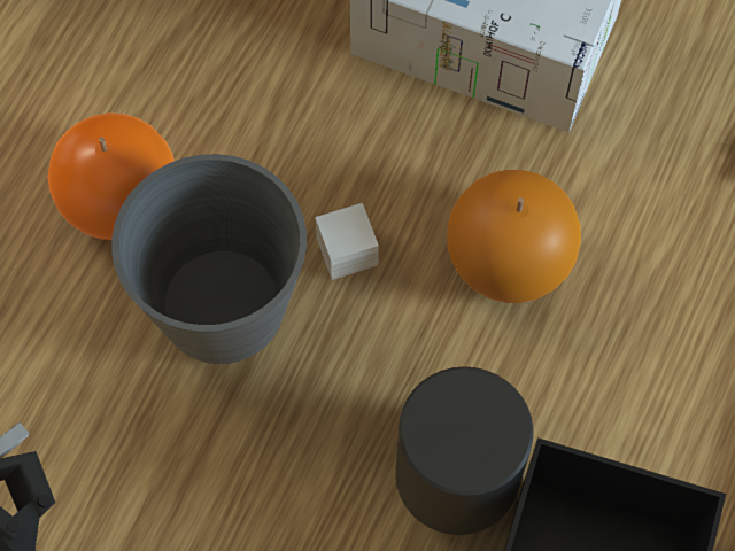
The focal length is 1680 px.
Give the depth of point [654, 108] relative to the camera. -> 0.87 m.
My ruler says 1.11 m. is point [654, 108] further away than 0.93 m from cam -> Yes.
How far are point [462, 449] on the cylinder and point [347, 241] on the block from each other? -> 0.17 m.
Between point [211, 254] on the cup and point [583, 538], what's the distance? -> 0.29 m.
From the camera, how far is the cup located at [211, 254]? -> 1.06 m.
